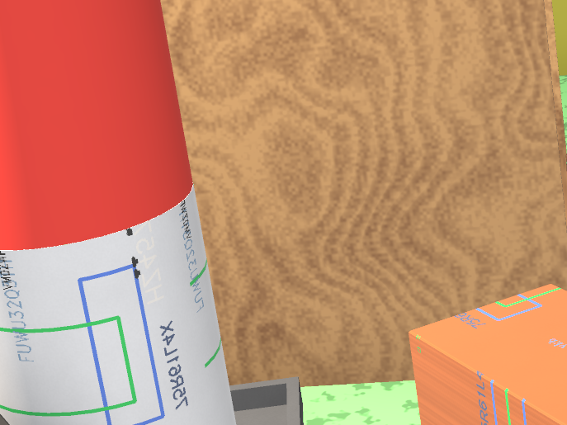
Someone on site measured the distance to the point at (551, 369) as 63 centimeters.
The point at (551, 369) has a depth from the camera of 63 centimeters.
